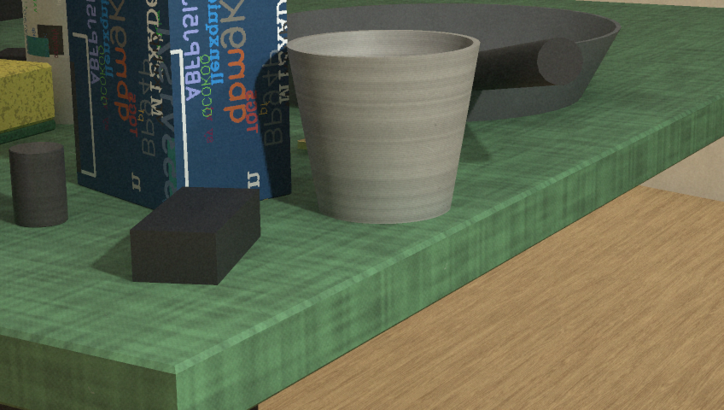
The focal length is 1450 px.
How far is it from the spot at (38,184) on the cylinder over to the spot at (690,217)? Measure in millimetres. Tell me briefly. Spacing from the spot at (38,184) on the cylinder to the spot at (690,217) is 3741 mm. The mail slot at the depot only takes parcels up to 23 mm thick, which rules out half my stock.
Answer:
Straight line: 3741 mm.
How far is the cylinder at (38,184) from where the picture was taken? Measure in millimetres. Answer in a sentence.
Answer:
It's 642 mm away.
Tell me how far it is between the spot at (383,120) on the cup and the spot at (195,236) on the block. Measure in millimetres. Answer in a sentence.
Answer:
It comes to 110 mm.
